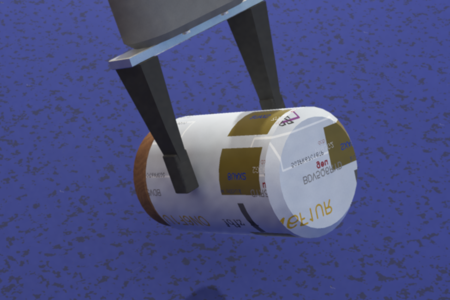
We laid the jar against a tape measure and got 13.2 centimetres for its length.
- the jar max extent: 13.2 centimetres
